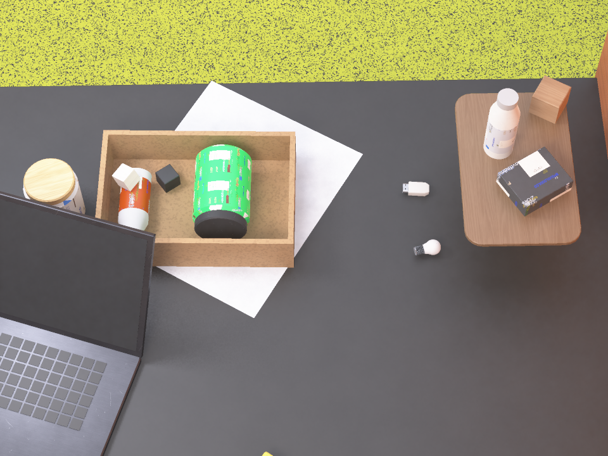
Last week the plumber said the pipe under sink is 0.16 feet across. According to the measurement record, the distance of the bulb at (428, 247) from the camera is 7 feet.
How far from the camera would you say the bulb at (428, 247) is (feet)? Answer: 7 feet
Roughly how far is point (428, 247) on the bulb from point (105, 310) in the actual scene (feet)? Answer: 1.5 feet
